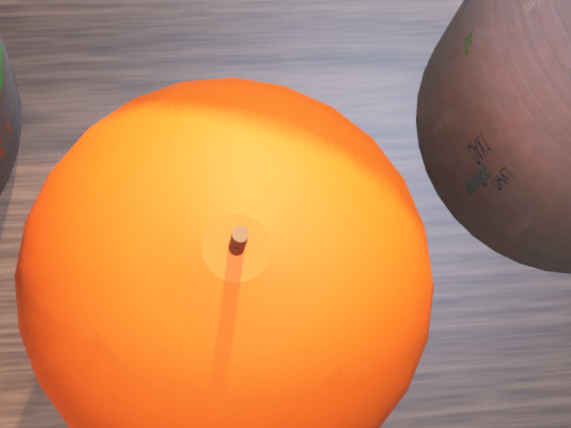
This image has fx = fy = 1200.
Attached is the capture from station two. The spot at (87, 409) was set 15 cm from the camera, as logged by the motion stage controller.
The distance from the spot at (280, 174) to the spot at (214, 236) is 1.2 cm.
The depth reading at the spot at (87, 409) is 15 cm.
